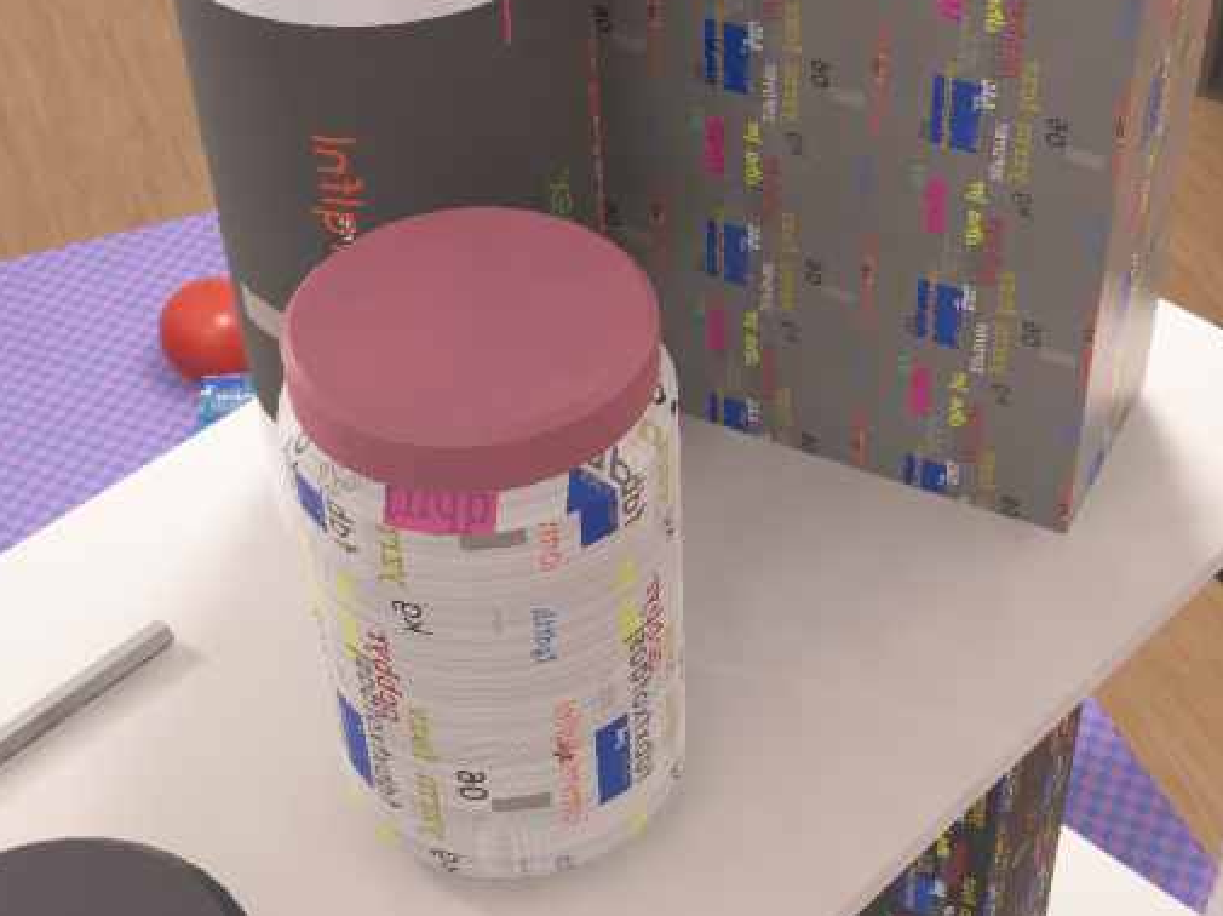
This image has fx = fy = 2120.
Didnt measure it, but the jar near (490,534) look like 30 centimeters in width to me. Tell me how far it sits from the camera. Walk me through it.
Real size ≈ 7.2 cm
Edge pixels: (301, 547), (679, 538)
Size in the image = √((679 − 301)² + (547 − 538)²) = 378 px
Distance from the camera = focal length × real size ÷ size in the image = 2120 × 7.2 ÷ 378 = 40.4 cm
